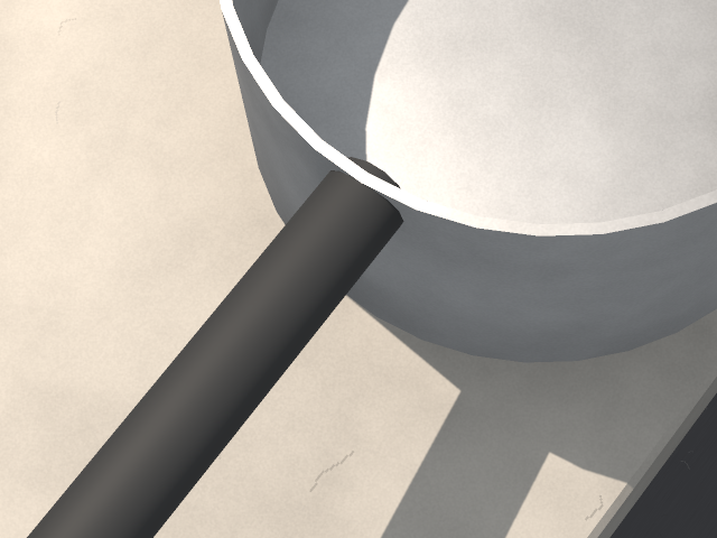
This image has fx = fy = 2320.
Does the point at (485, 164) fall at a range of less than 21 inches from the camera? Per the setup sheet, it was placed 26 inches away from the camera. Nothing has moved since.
No.
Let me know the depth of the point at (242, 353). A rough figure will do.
The camera is 21 inches from the point at (242, 353).
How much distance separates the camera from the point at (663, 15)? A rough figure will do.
Depth: 27 inches.
